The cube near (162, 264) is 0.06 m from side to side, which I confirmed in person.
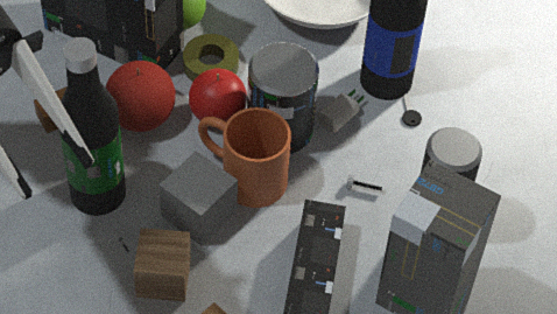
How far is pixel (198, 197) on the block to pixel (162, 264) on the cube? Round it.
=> Around 0.09 m.
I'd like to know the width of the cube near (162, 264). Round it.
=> 0.06 m.
